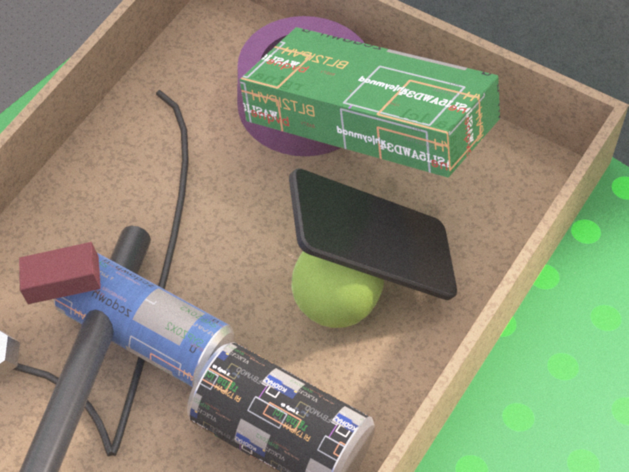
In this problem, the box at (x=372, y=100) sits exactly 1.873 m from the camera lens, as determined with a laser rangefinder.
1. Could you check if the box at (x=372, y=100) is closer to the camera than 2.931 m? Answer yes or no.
yes
